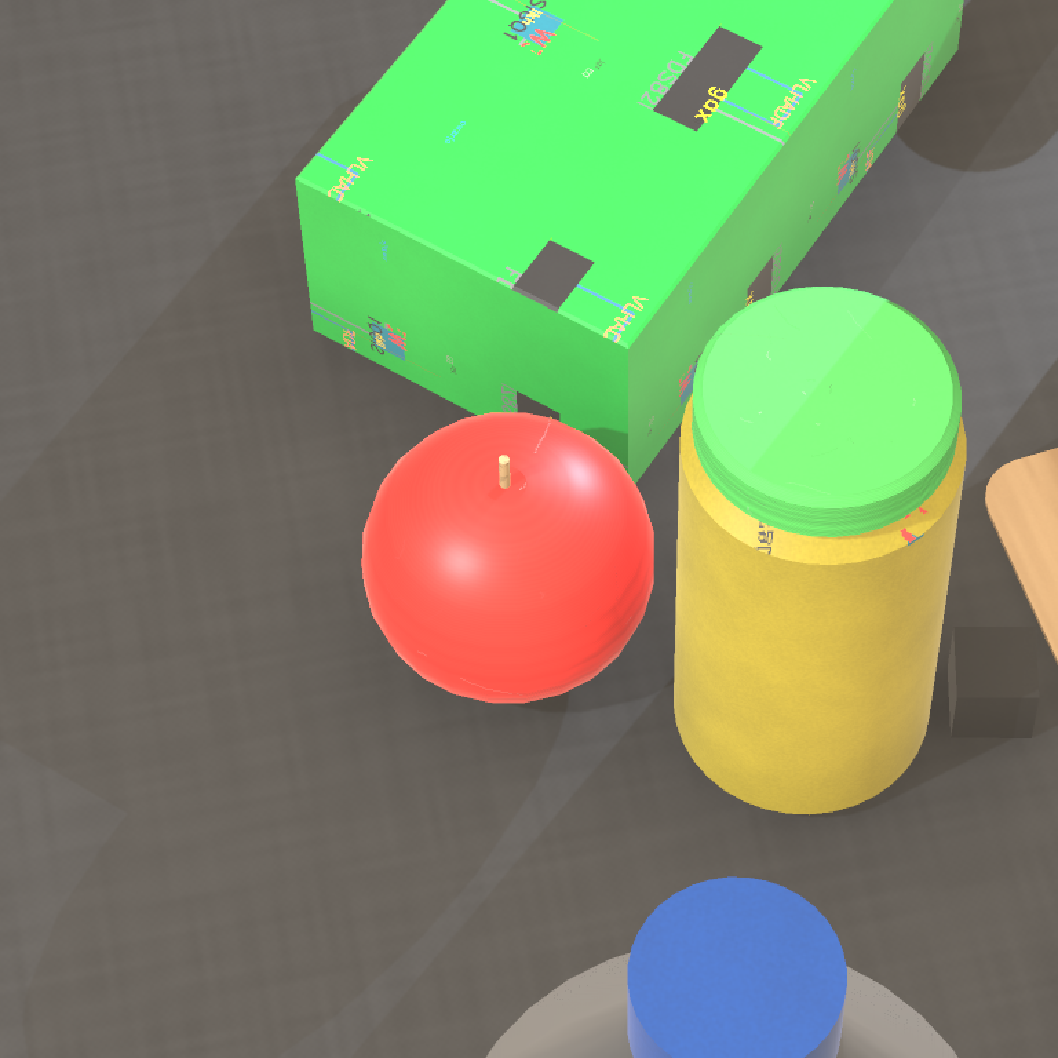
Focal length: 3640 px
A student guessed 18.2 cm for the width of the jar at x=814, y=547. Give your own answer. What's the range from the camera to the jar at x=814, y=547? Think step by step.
Actual span ≈ 6.0 cm
Opposite edges: (678, 546), (952, 553)
Span in pixels = sqrt((952 - 678)^2 + (553 - 546)^2) = 274 px
Distance from the camera = focal length * actual span / span in pixels = 3640 * 6.0 / 274 = 79.7 cm
